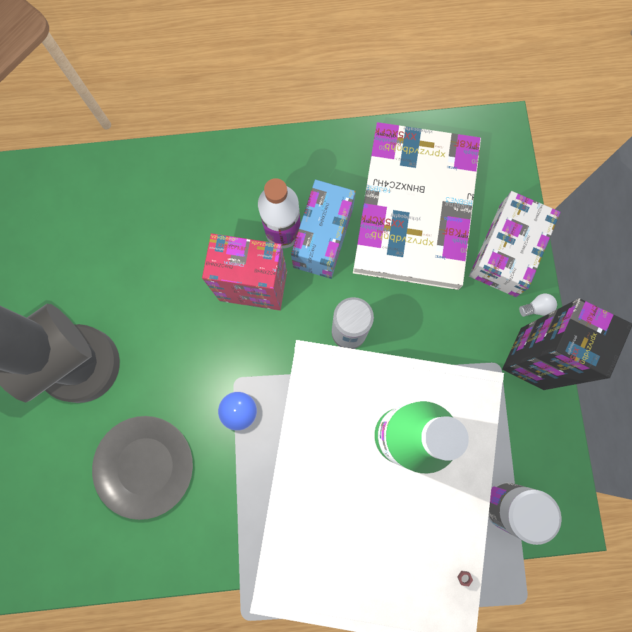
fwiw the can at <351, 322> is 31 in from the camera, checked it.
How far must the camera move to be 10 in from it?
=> 21 in
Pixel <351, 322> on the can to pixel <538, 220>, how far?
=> 13 in
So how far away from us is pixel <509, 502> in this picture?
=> 30 in
